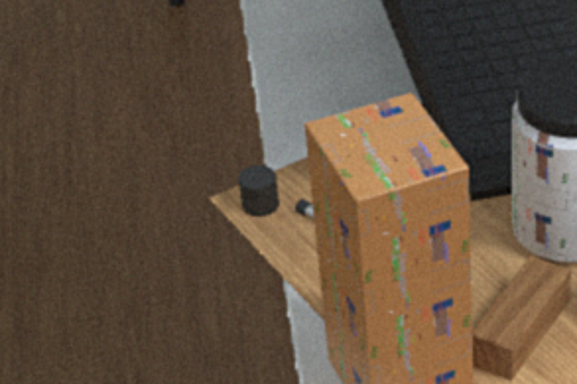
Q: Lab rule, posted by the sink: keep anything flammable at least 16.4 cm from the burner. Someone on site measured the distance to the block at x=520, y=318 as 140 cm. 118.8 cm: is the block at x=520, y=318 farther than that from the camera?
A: Yes
